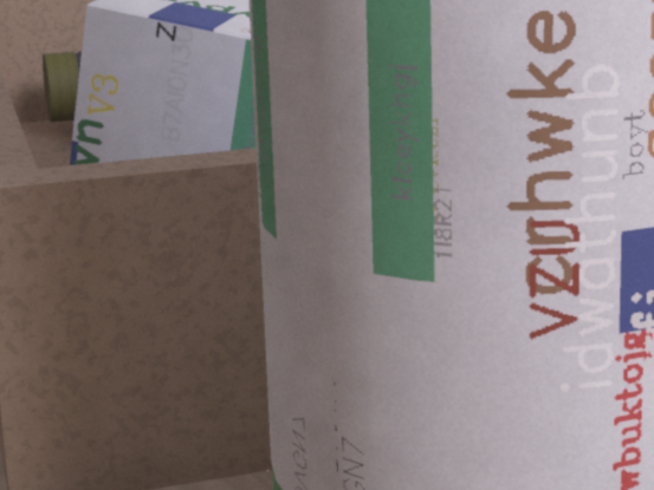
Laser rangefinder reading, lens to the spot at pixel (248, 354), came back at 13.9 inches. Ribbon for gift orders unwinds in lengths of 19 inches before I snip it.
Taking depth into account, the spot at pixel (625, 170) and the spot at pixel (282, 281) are 2.4 inches apart.
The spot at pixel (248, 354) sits 13.9 inches from the camera.
